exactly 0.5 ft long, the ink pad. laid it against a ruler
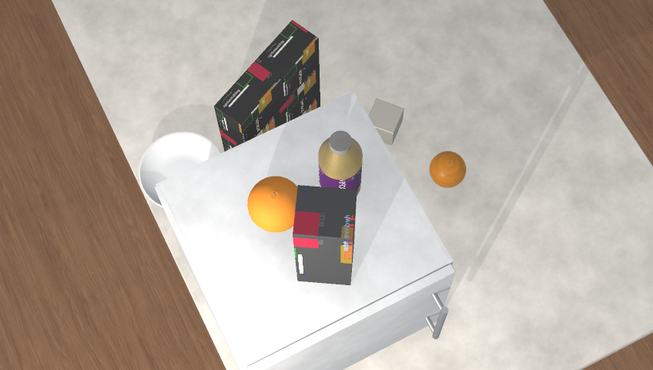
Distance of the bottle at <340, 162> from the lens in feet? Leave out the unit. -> 4.9
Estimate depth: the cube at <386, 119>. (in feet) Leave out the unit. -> 6.2
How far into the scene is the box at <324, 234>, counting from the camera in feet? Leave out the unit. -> 4.5
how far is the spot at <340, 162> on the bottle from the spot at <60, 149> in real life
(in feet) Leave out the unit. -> 5.2
